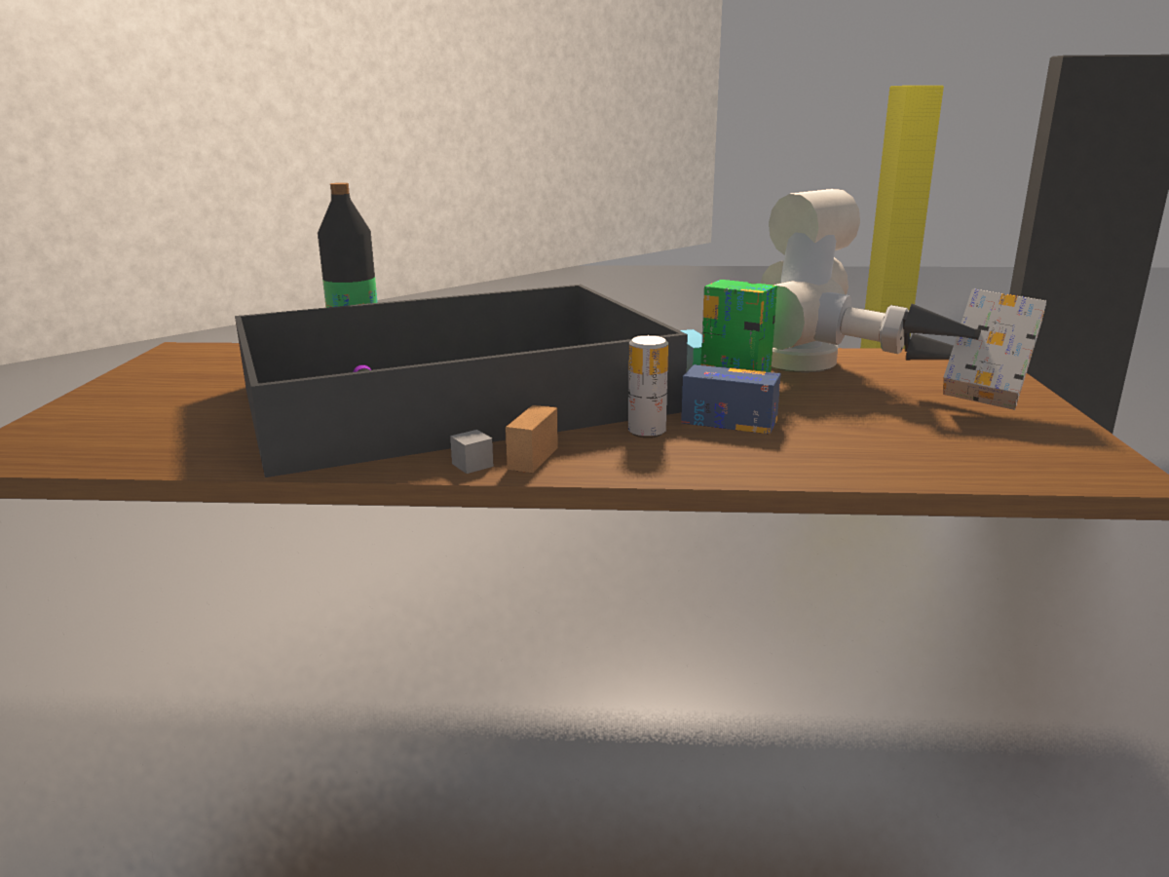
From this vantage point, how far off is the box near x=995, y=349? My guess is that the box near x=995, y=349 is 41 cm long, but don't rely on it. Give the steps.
Real size ~ 16.2 cm
Endpoints: (977, 401), (1009, 294)
Apparent size = sqrt((1009 - 977)**2 + (401 - 294)**2) = 112 px
Focal length ~ 880 px
Distance = focal length * real size / apparent size = 880 * 16.2 / 112 = 127.3 cm
